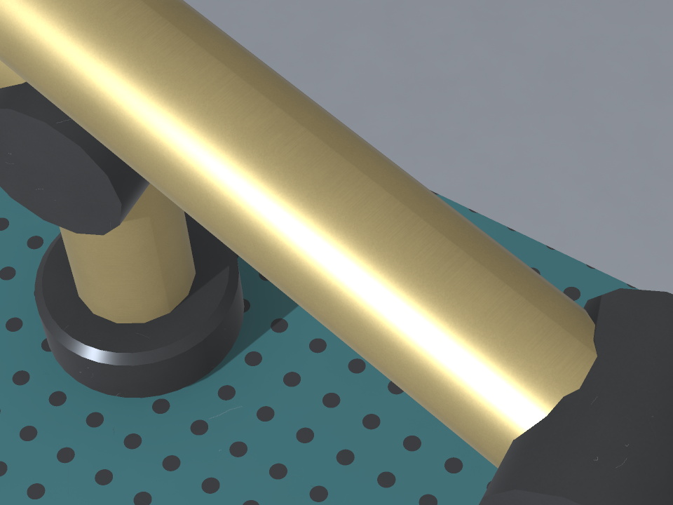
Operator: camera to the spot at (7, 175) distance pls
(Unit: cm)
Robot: 74.3 centimetres from the camera.
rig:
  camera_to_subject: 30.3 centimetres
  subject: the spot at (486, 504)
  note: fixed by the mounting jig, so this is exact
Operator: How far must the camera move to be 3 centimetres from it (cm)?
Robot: That comes to 27.3 centimetres.
